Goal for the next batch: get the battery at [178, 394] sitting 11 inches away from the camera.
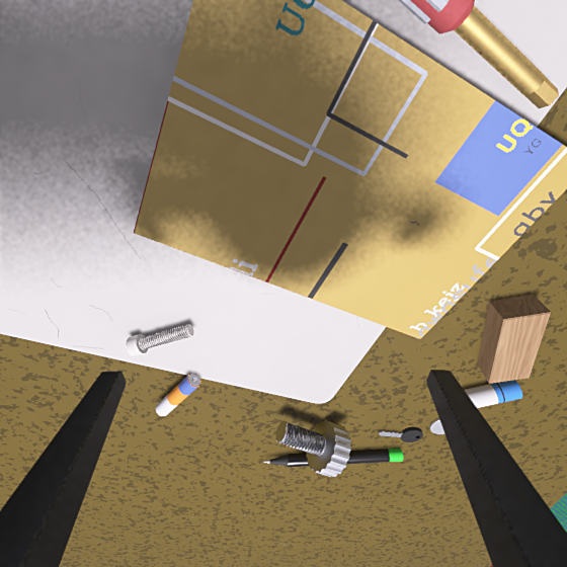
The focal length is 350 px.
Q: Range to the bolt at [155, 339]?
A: 8 inches
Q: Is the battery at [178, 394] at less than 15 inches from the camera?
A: Yep
